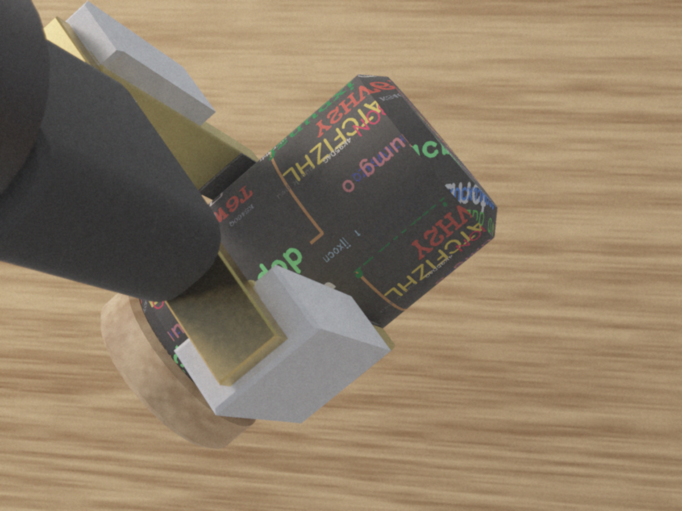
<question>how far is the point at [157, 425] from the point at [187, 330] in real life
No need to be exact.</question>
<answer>52 centimetres.</answer>
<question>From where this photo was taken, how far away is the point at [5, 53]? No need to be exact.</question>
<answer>17 centimetres.</answer>
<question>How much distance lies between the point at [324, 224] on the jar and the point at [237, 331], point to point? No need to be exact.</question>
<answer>8 centimetres.</answer>
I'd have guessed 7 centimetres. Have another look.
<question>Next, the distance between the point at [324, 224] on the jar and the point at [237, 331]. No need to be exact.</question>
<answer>8 centimetres.</answer>
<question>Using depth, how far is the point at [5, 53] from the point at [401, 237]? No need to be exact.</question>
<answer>15 centimetres.</answer>
